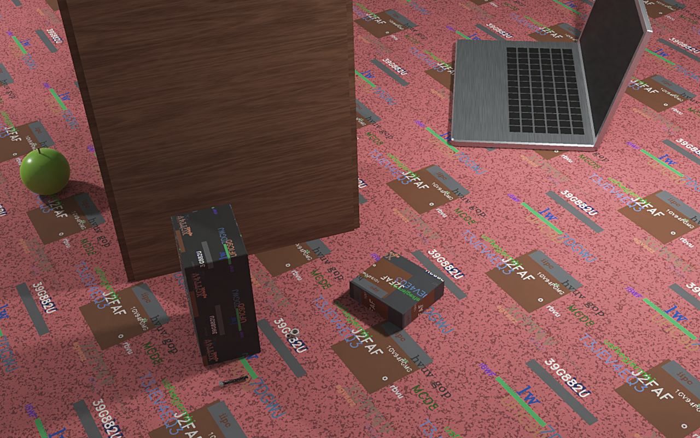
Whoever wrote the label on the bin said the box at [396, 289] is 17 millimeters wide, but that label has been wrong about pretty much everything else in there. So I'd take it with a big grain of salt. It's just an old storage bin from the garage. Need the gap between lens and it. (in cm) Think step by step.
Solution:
Actual size ≈ 9.0 cm
Endpoints: (366, 269), (427, 307)
Size in pixels = √((427 − 366)² + (307 − 269)²) = 72 px
Focal length ≈ 910 px
Depth = focal length × actual size ÷ size in pixels = 910 × 9.0 ÷ 72 = 113.8 cm
